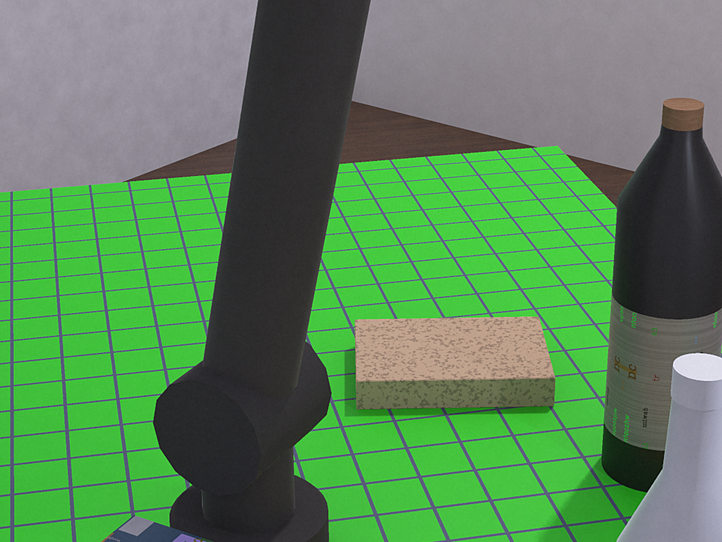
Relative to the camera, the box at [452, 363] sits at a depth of 54.1 inches.
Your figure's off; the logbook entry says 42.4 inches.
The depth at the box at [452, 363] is 42.4 inches.
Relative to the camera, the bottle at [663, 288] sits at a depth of 35.7 inches.
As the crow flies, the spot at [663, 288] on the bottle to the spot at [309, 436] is 10.5 inches.
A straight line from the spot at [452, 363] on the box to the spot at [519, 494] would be 5.5 inches long.
